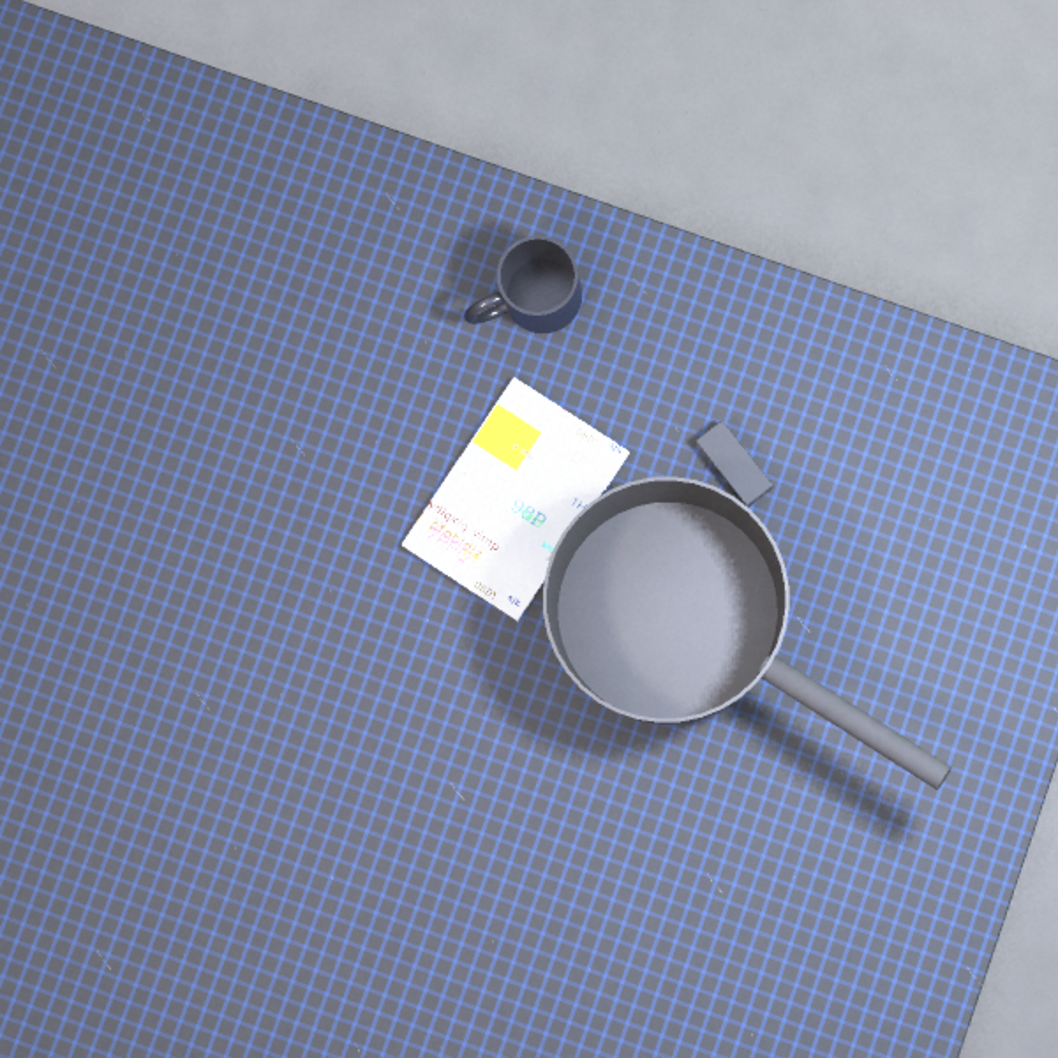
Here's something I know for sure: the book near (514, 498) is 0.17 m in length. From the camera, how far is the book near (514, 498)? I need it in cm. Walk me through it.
Physical size: about 17.0 cm, as given
Opposite edges: (459, 583), (570, 415)
Apparent size = sqrt((570 - 459)^2 + (583 - 415)^2) = 201 px
Focal length: about 2390 px
Distance = focal length * physical size / apparent size = 2390 * 17.0 / 201 = 202.1 cm
